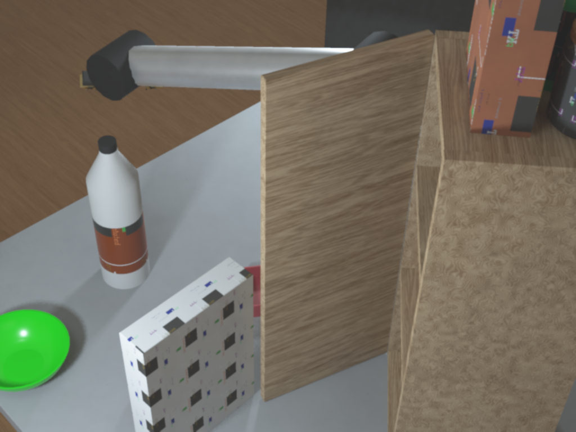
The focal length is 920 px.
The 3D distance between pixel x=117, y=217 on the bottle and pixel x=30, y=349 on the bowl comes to 0.27 m.
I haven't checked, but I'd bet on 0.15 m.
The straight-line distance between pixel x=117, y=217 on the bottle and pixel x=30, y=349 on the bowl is 0.27 m.
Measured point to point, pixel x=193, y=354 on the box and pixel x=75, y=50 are 2.6 m apart.
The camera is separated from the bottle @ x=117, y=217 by 1.56 m.
